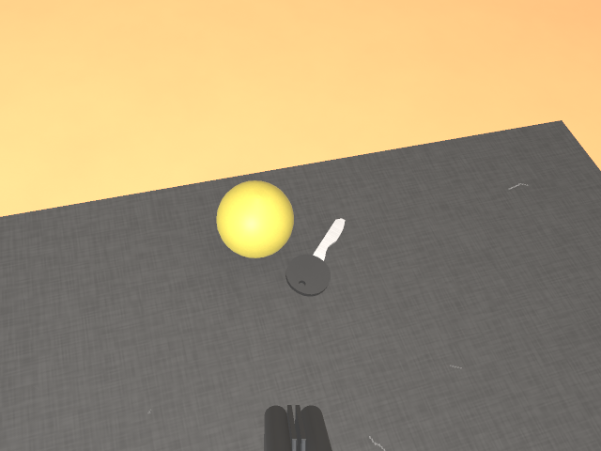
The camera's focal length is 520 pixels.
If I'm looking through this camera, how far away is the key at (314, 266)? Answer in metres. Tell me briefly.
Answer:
0.299 m from the camera.
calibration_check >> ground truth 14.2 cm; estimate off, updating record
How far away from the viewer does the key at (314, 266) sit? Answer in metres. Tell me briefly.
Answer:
You said it's 0.142 m.
